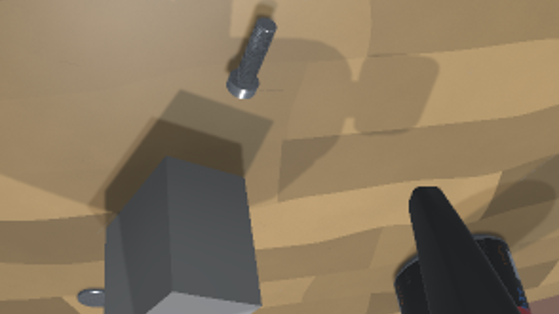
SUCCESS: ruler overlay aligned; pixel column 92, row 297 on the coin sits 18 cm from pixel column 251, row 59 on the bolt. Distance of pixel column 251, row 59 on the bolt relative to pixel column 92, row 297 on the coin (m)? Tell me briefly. Straight line: 0.18 meters.
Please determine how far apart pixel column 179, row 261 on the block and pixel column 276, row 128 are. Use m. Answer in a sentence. I get 0.057 meters.
